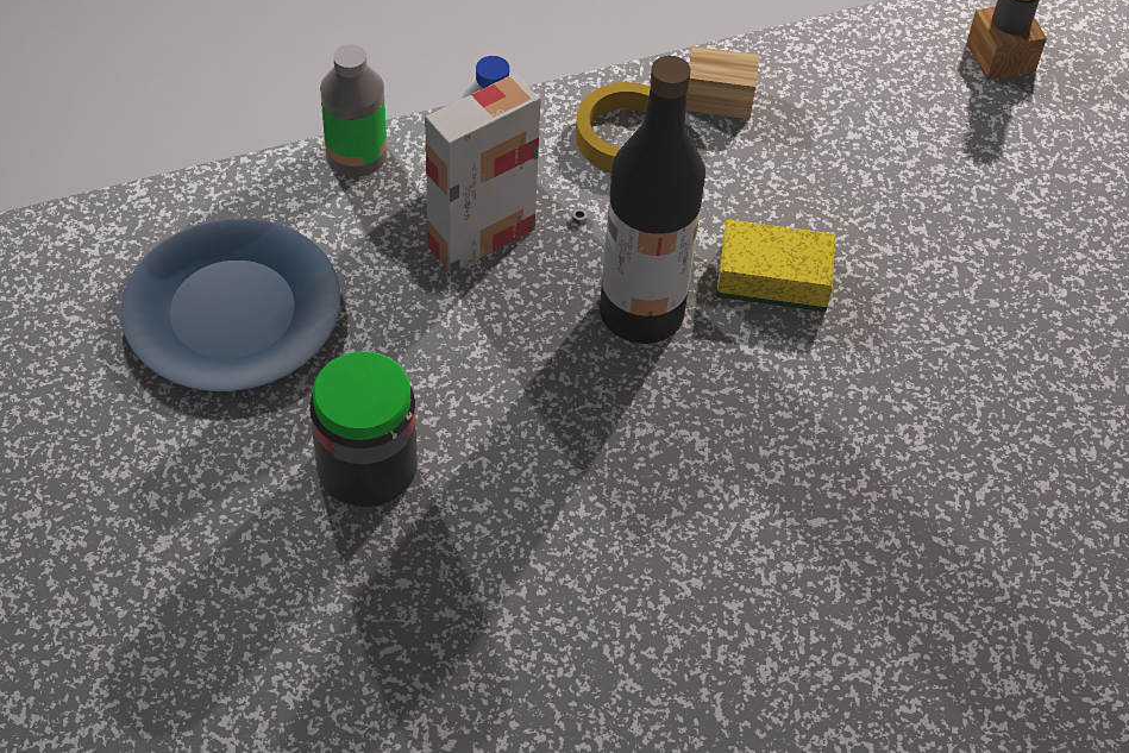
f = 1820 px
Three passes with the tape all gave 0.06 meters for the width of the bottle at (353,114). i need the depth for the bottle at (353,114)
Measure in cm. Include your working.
Physical size = 6.0 cm (given)
Endpoints: (323, 112), (384, 108)
Apparent size = sqrt((384 - 323)^2 + (112 - 108)^2) = 61 px
Distance from the camera = focal length * physical size / apparent size = 1820 * 6.0 / 61 = 179.0 cm
